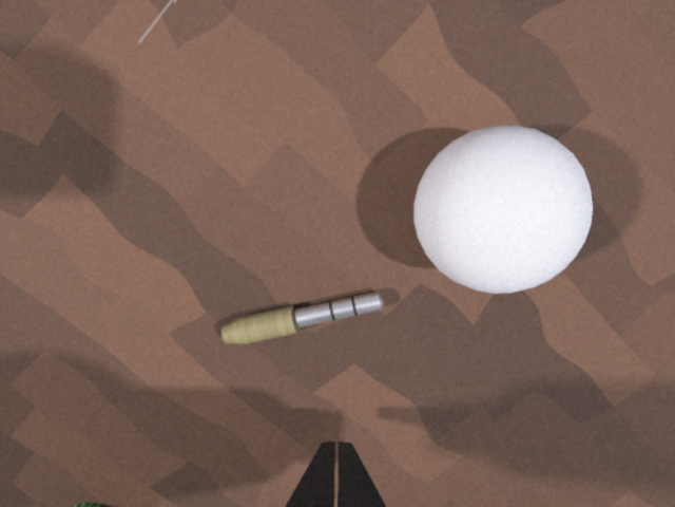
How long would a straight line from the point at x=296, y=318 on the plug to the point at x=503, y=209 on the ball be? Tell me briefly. 0.075 m
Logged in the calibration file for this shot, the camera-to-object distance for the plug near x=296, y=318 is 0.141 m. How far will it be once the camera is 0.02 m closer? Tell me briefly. Going by the figure you gave, it's 0.121 m.
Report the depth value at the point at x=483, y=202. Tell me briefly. The depth is 0.097 m.
